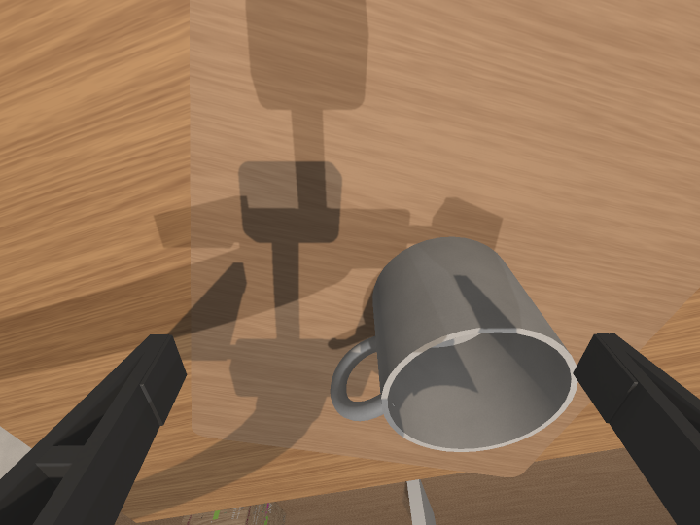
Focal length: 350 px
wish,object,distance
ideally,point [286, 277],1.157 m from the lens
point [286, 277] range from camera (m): 0.223
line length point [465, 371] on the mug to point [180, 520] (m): 2.773
